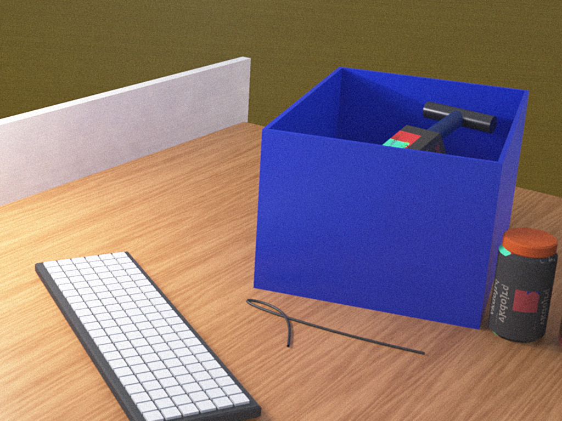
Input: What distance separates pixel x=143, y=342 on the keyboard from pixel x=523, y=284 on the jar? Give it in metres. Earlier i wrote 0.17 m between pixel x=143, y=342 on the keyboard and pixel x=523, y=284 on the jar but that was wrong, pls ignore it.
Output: 0.457 metres
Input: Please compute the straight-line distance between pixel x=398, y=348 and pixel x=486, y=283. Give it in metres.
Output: 0.149 metres
